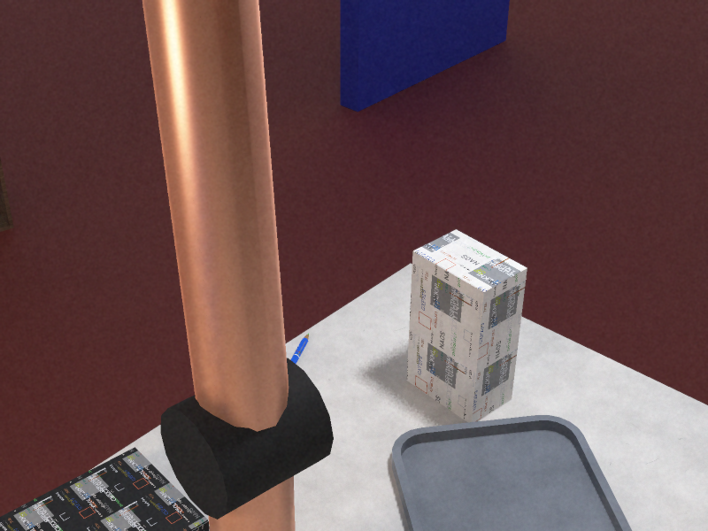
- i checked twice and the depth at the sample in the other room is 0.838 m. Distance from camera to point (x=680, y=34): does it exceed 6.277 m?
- no
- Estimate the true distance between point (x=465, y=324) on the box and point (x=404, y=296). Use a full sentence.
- The direct distance between point (x=465, y=324) on the box and point (x=404, y=296) works out to 0.238 m.
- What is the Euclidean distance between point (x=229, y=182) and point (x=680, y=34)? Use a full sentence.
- A straight line from point (x=229, y=182) to point (x=680, y=34) would be 3.624 m long.
